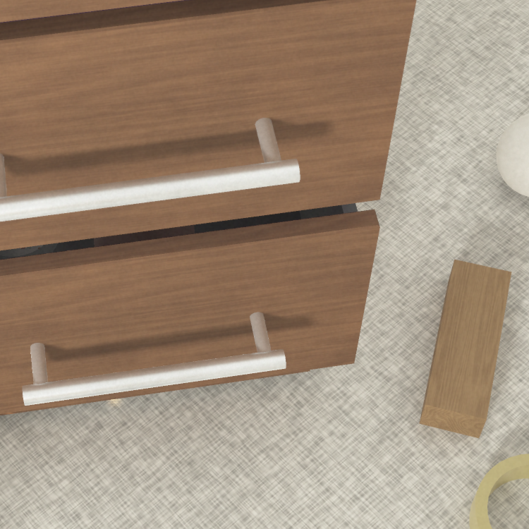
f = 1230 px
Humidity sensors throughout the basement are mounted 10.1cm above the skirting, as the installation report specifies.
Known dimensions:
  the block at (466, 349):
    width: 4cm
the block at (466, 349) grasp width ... 4cm.
